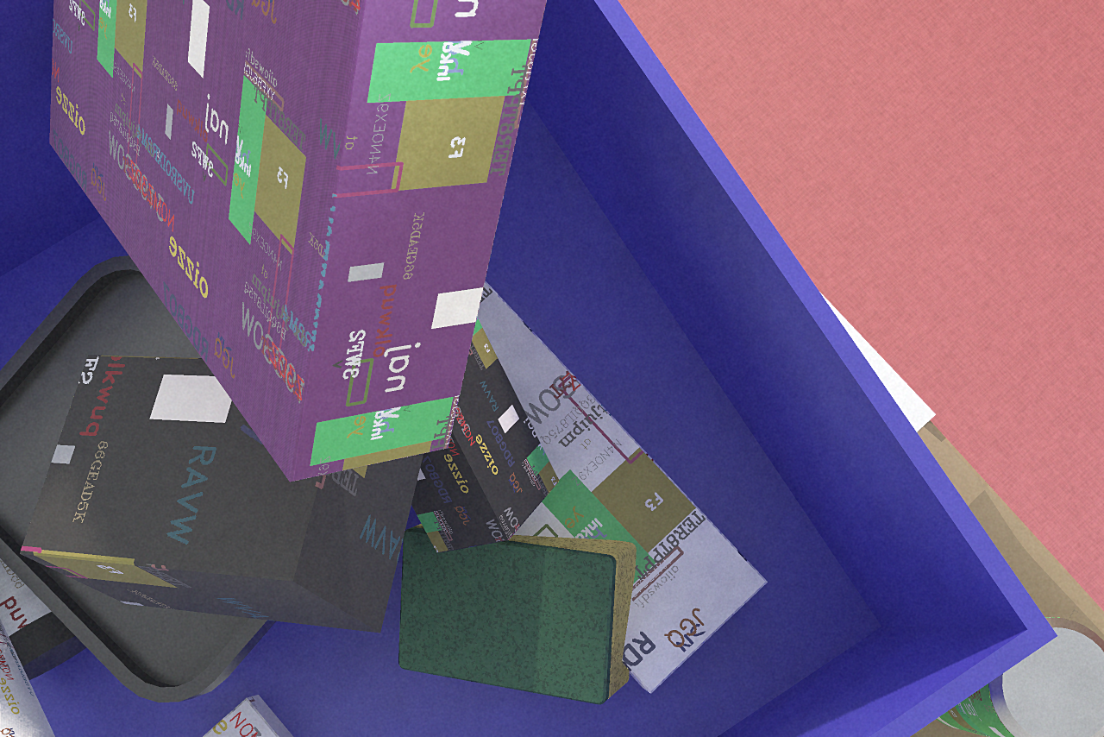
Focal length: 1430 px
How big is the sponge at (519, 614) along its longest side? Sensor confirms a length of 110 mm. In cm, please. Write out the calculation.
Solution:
Actual size = 11.0 cm (your figure)
Answer: 11.0 cm
